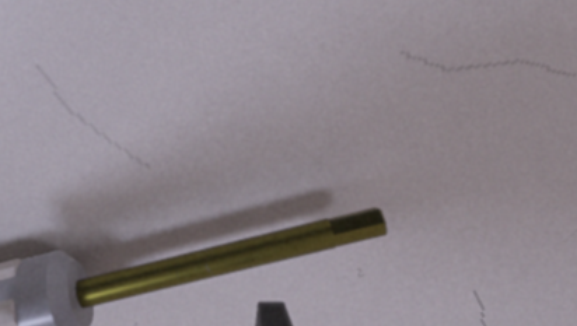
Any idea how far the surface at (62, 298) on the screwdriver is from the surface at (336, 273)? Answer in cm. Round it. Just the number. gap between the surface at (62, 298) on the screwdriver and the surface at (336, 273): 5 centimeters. 5
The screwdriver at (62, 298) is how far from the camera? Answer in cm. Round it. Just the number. 8
